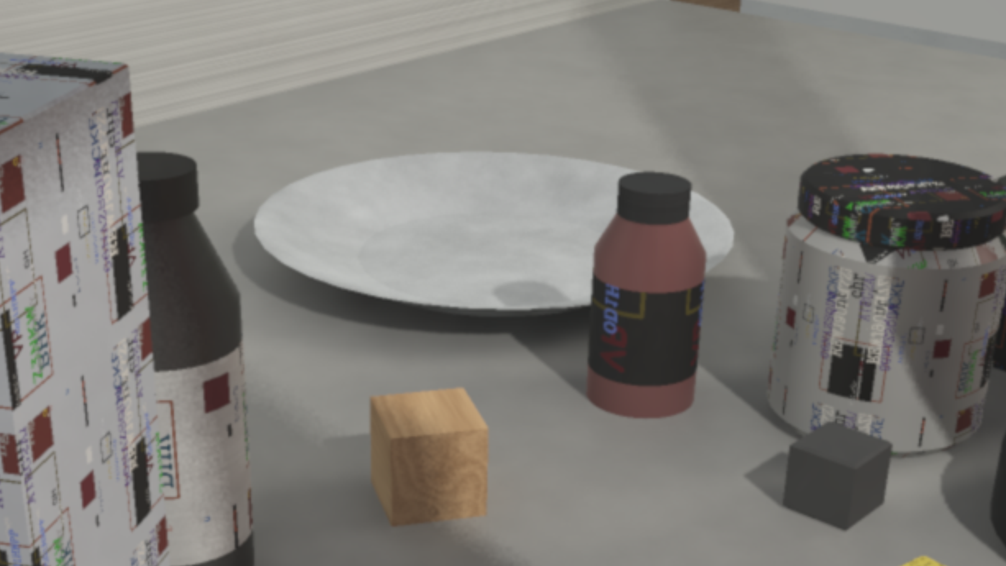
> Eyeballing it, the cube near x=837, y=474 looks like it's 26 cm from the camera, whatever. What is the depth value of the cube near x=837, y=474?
57.8 cm
